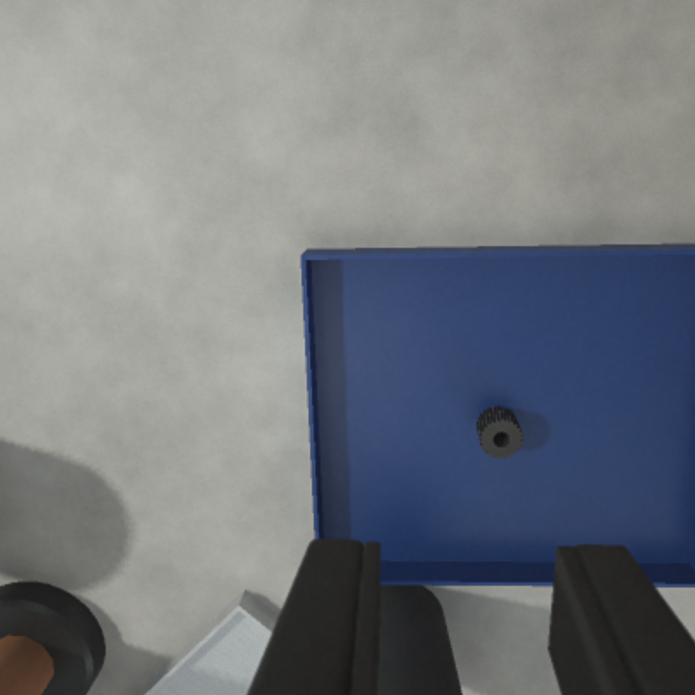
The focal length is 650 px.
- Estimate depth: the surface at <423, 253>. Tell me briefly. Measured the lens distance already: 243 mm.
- The camera is separated from the surface at <423, 253> by 243 mm.
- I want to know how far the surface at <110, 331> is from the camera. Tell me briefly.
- The camera is separated from the surface at <110, 331> by 282 mm.
